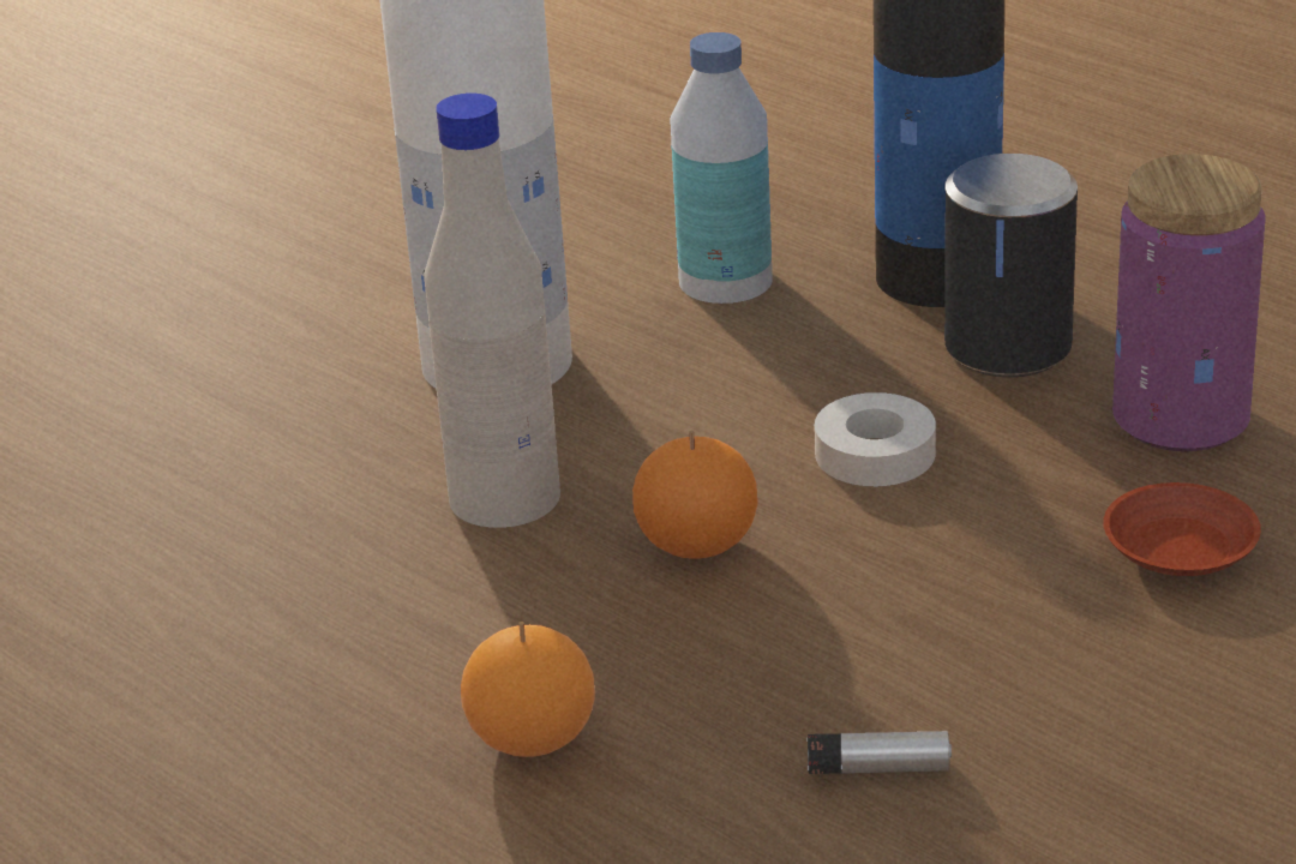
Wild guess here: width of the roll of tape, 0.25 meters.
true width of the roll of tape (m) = 0.06
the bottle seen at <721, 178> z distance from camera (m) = 1.58
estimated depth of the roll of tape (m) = 1.44
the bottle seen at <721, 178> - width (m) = 0.06
